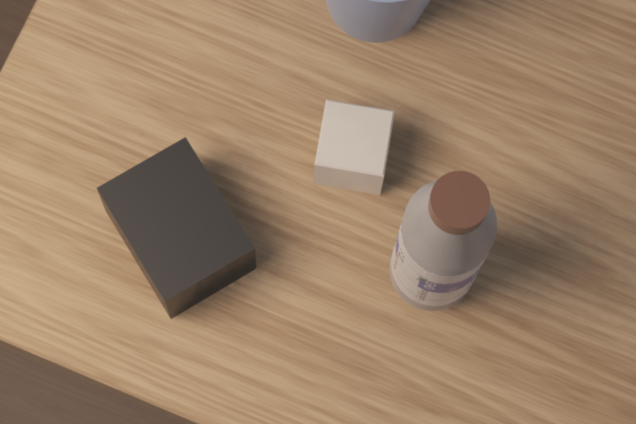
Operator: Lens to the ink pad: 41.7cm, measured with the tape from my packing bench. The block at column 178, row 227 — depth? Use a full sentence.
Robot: The camera depth at the block at column 178, row 227 is 88.4cm.
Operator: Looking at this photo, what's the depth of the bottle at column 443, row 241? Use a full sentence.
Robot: The range from the camera to the bottle at column 443, row 241 is 80.4cm.
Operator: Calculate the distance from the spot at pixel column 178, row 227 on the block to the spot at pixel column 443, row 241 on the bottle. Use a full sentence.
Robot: Measured in 3D, the distance from the spot at pixel column 178, row 227 on the block to the spot at pixel column 443, row 241 on the bottle is 16.3cm.
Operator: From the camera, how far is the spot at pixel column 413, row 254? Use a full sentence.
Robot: Relative to the camera, the spot at pixel column 413, row 254 sits at a depth of 83.1cm.
